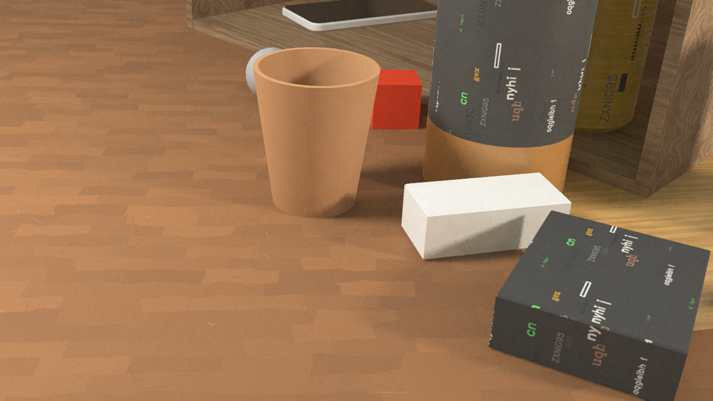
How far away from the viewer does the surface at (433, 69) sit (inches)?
18.4 inches

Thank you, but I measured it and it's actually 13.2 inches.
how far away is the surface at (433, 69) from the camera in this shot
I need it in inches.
13.2 inches

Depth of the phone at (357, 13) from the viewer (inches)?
22 inches

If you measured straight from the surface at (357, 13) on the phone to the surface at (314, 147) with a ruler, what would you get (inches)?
11 inches

